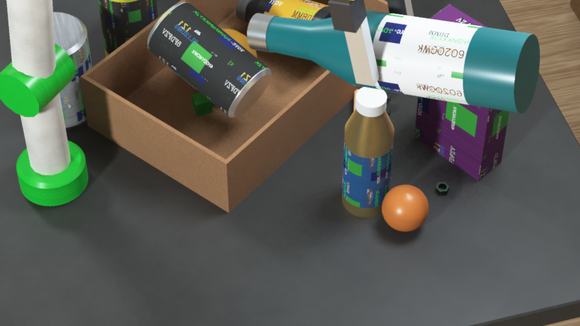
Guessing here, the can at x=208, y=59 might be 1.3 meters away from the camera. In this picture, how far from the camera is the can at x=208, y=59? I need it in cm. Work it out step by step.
Physical span ≈ 13.1 cm
Opposite edges: (160, 18), (257, 99)
Span in the image = √((257 - 160)² + (99 - 18)²) = 126 px
Focal length ≈ 1360 px
Distance from the camera = focal length × physical span / span in the image = 1360 × 13.1 / 126 = 141.4 cm
